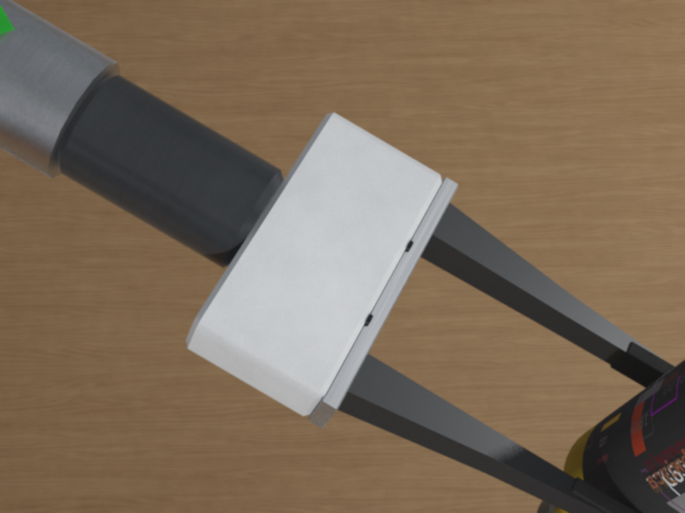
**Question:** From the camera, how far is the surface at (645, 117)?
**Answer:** About 181.4 cm

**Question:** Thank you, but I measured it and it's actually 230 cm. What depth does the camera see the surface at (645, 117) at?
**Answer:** 230 cm

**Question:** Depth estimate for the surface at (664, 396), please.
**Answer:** About 49.7 cm

